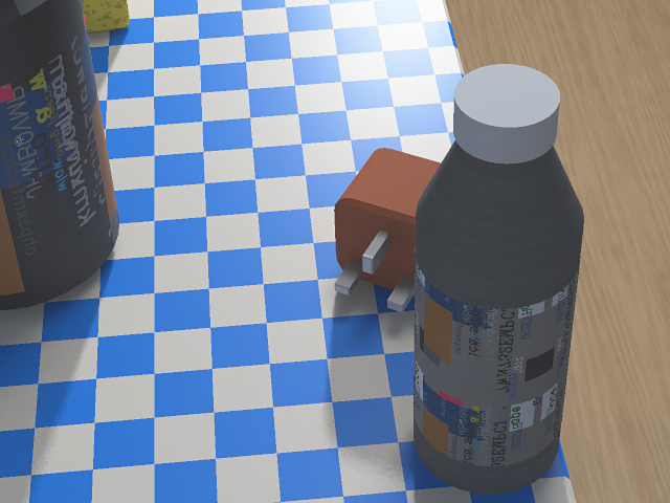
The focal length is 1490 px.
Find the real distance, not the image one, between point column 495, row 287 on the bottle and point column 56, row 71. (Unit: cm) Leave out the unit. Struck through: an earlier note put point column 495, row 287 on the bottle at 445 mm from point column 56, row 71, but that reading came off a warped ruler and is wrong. 18
